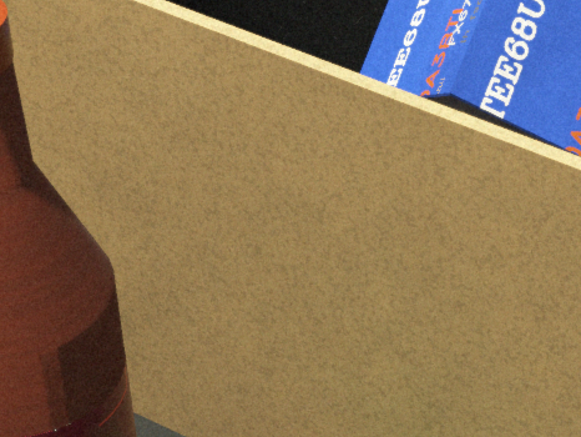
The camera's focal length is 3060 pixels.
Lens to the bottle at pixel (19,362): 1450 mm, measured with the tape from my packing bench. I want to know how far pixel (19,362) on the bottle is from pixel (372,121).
It comes to 219 mm.
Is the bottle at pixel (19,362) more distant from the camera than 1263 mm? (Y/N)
Y.
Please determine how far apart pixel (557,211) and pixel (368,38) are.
530 mm
